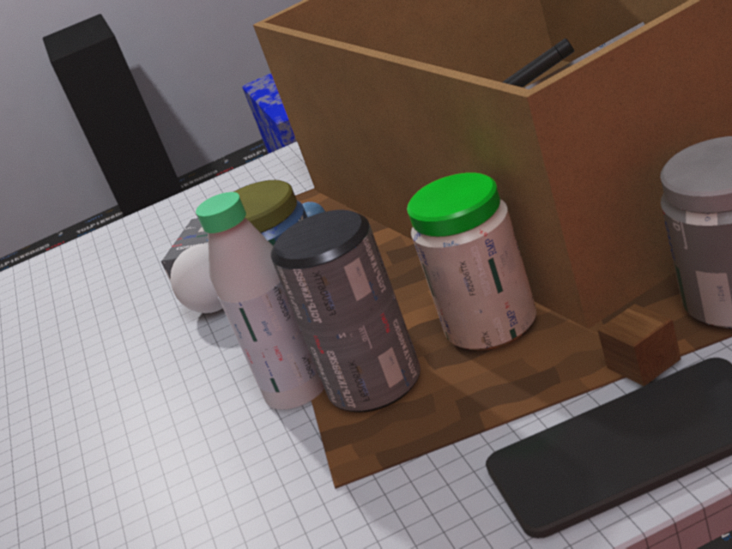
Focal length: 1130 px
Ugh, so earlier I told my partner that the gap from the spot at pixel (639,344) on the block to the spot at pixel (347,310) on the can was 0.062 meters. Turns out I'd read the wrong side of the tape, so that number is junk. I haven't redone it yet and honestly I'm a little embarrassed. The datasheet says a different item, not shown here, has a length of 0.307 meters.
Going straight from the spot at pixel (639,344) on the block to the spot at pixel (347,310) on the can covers 0.177 meters.
